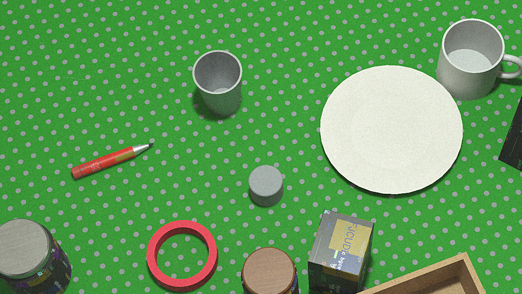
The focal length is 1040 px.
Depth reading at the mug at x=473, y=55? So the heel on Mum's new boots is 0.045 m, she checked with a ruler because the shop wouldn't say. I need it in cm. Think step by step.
True size ≈ 11.1 cm
Edge pixels: (442, 85), (502, 37)
Size in pixels = √((502 − 442)² + (85 − 37)²) = 77 px
Distance = focal length × true size / size in pixels = 1040 × 11.1 / 77 = 149.9 cm
